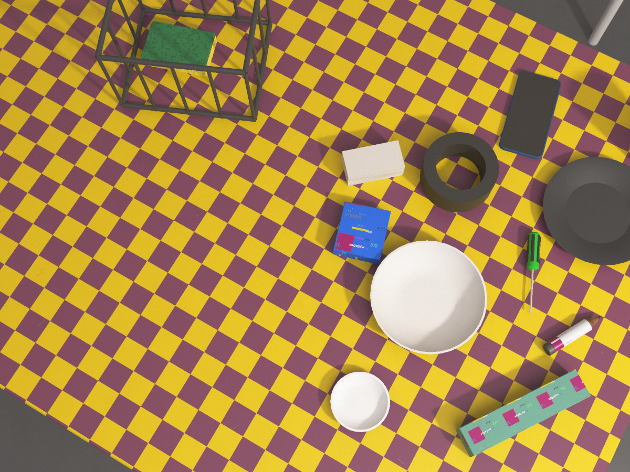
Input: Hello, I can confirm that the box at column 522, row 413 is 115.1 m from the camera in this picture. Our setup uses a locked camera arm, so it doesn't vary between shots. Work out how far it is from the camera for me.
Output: 115.1 m can't be right. It looks like about 115.1 cm.
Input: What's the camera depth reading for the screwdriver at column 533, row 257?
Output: 123.6 cm
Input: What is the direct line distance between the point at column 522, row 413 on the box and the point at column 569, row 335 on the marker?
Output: 14.1 cm
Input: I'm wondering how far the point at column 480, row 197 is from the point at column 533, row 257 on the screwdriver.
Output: 12.2 cm
